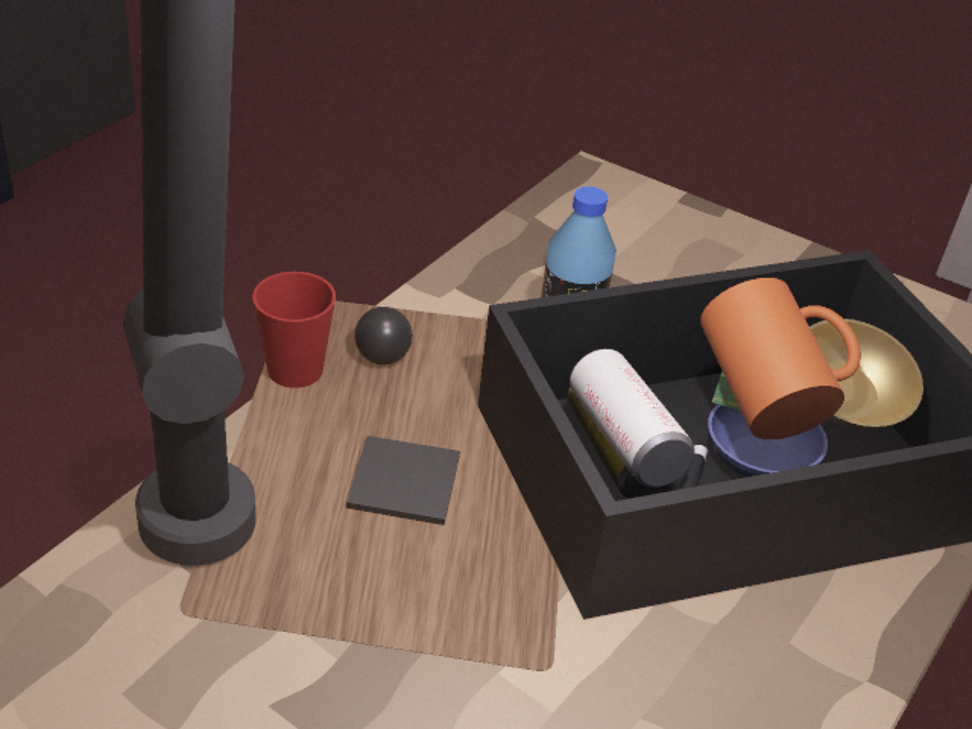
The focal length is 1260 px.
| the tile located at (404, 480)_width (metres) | 0.09 |
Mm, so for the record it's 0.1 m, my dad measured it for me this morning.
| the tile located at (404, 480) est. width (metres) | 0.1 |
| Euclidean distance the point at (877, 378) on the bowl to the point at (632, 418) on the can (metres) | 0.32 |
